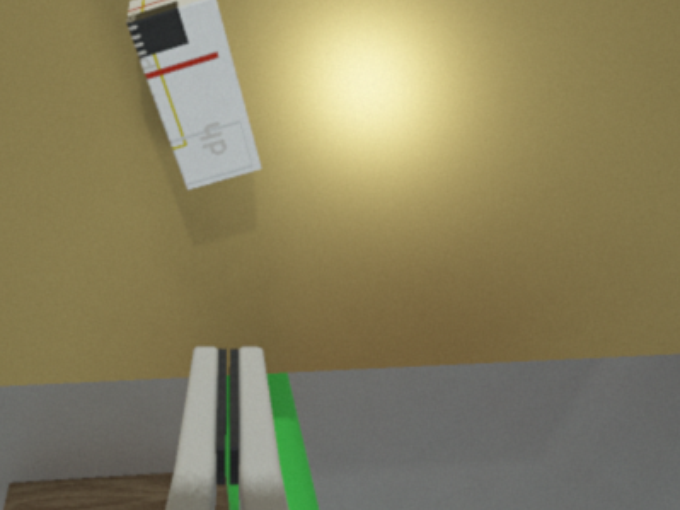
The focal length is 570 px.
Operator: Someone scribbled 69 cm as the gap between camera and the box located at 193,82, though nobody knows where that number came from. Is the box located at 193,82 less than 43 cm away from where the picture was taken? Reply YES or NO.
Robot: YES
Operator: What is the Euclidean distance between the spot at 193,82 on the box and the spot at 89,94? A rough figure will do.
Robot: 7 cm
